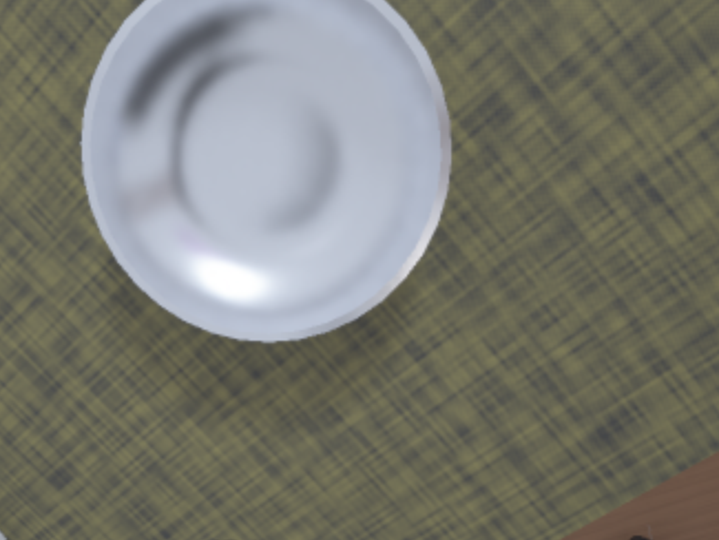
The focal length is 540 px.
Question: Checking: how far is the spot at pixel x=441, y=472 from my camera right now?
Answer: about 22.5cm

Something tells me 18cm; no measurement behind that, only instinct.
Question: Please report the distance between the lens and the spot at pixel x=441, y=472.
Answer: about 22.5cm

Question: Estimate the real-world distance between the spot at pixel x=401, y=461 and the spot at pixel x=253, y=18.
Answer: about 17.3cm

